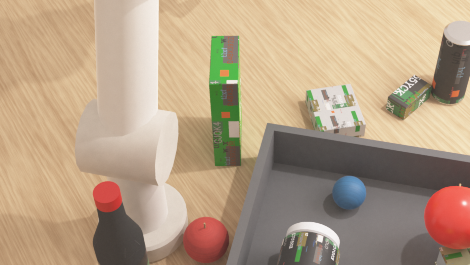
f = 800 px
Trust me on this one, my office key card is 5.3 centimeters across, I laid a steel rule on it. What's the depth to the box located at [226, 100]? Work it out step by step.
Physical size ≈ 4.2 cm
Endpoints: (210, 101), (241, 100)
Apparent size = √((241 − 210)² + (101 − 100)²) = 31 px
Depth = focal length × physical size ÷ apparent size = 800 × 4.2 ÷ 31 = 108.4 cm
